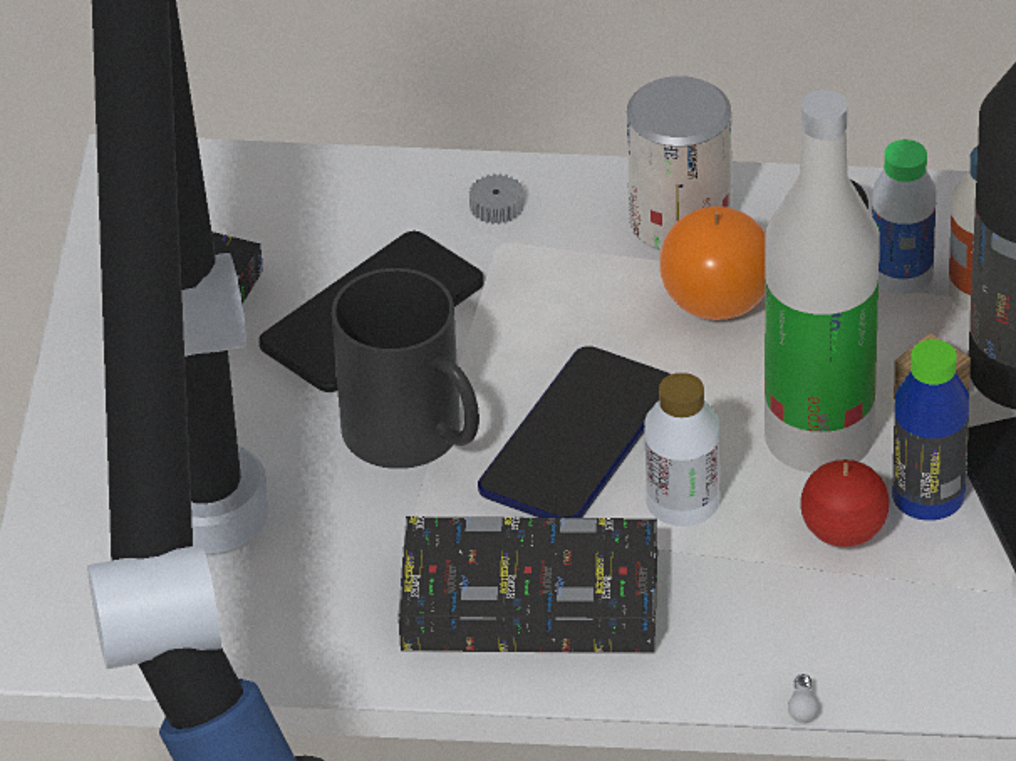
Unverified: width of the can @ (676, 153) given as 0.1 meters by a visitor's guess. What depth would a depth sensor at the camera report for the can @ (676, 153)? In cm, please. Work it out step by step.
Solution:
Real span ≈ 7.2 cm
Edges: (627, 162), (730, 162)
Apparent span = 730 - 627 = 103 px
Focal length ≈ 5050 px
Distance from the camera = focal length * real span / apparent span = 5050 * 7.2 / 103 = 353.0 cm
